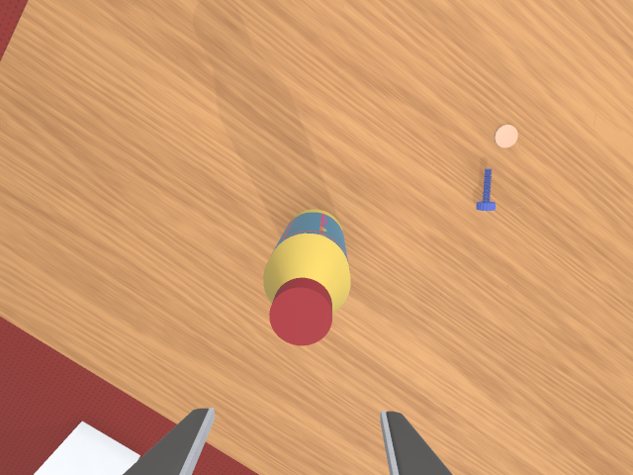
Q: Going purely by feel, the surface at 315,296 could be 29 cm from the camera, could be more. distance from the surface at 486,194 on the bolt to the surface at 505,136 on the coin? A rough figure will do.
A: 5 cm
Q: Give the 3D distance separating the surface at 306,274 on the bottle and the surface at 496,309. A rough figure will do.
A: 23 cm
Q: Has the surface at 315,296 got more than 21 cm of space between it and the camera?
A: No
